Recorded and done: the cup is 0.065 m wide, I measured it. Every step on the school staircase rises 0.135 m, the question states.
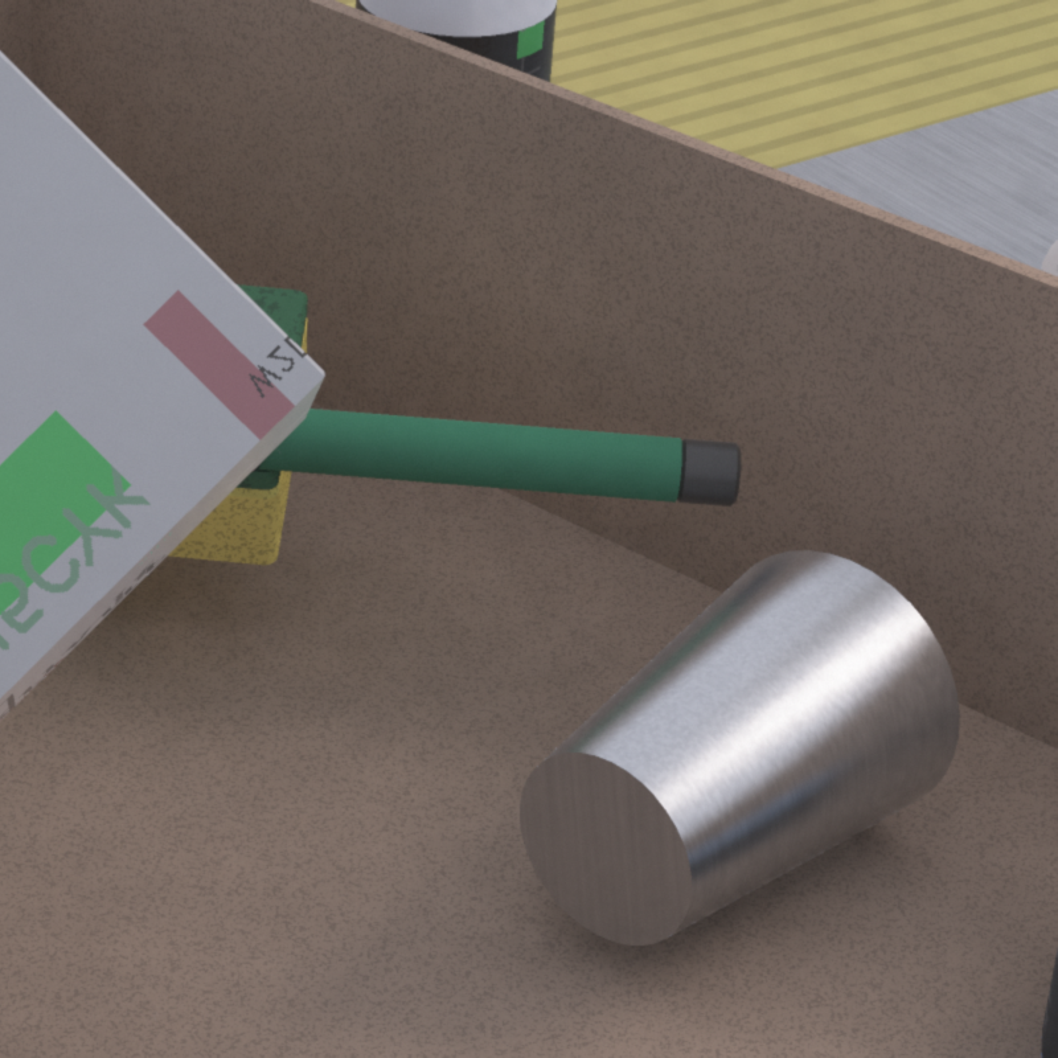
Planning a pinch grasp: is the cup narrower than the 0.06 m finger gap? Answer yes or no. no
